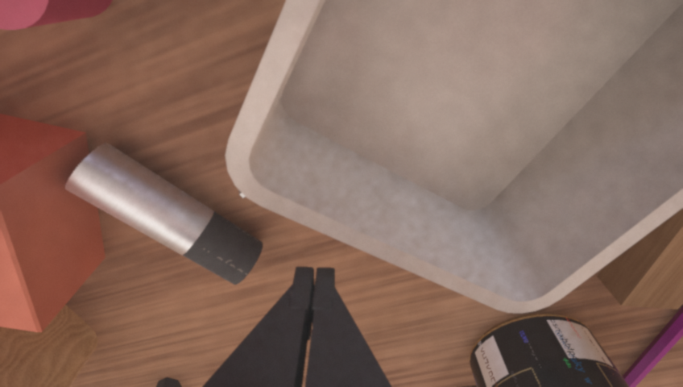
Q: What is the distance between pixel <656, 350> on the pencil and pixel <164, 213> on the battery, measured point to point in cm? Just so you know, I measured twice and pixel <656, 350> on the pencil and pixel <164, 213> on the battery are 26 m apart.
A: 26 m can't be right. It looks like about 26 centimeters.
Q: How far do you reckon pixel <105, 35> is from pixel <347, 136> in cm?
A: approx 8 centimeters
